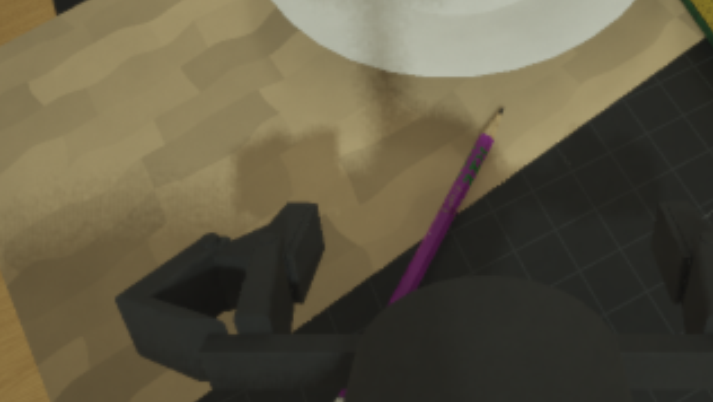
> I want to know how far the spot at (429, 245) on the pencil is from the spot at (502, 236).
0.03m or so.
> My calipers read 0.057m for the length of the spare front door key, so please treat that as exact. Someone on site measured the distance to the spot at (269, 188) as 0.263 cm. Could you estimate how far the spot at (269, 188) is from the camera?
I think there's been a mix-up: it looks like 0.263m, not 0.263 cm.
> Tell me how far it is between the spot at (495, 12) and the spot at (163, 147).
0.164m or so.
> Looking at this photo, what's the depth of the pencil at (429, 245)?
About 0.229m from the camera.
